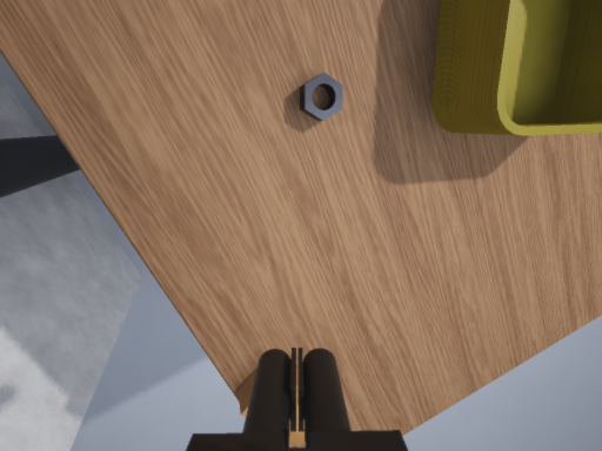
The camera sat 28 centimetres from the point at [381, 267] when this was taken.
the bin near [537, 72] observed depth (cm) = 26
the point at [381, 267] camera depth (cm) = 28
